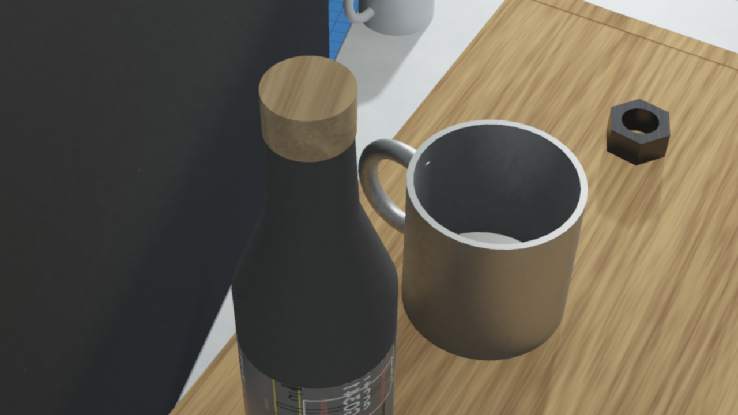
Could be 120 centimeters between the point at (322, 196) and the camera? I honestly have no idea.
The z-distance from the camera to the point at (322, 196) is 39 centimeters.
